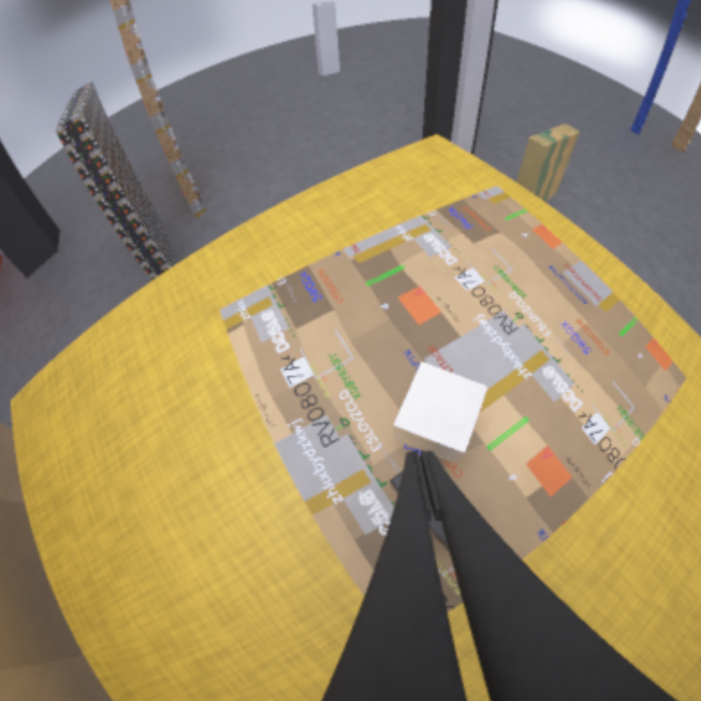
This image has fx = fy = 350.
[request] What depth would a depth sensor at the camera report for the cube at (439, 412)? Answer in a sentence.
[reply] The range from the camera to the cube at (439, 412) is 0.224 metres.
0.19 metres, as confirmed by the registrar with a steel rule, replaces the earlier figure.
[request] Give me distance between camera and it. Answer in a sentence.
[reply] The cube at (439, 412) has a depth from the camera of 0.19 metres.
